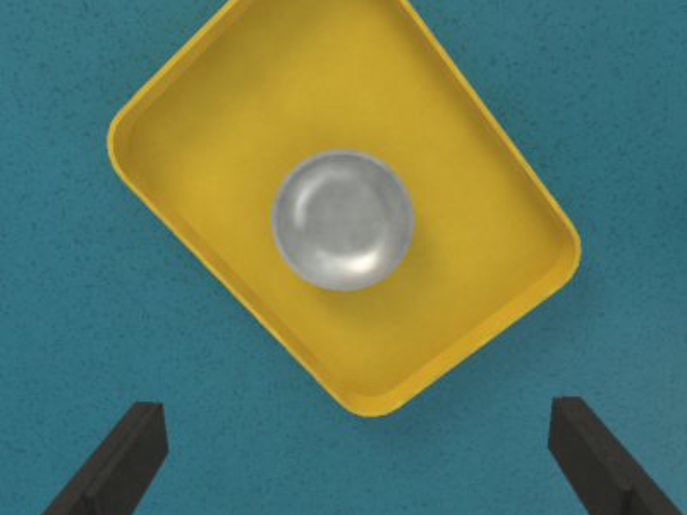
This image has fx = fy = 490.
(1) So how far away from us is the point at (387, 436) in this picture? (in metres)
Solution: 0.372 metres
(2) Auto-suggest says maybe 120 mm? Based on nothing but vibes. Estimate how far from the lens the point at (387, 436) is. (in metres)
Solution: 0.372 metres
